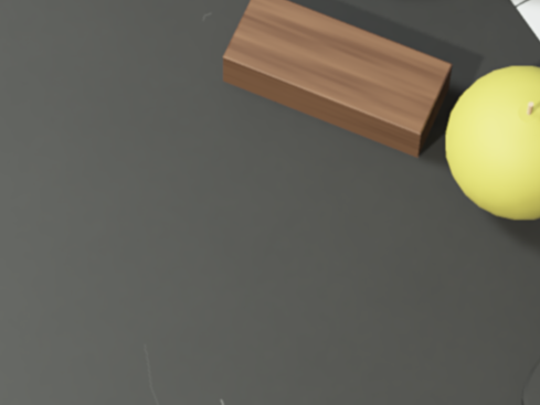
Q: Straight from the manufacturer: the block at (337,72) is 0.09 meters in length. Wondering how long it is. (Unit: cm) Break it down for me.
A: Physical span ≈ 9.0 cm, as given
Answer: 9.0 cm
